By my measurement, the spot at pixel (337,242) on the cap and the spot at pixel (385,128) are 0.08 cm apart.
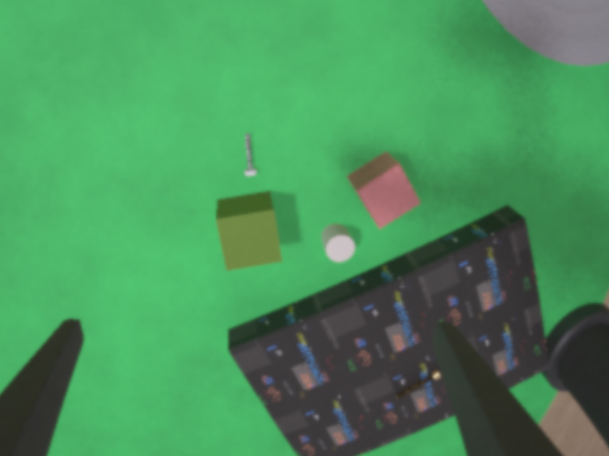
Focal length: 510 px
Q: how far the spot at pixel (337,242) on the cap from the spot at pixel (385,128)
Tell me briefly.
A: About 0.08 m, going by the photo. Is 0.08 cm a typo?
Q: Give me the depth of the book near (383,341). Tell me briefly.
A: Its depth is about 0.354 m.
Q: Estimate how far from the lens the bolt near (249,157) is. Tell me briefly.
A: Close to 0.311 m.
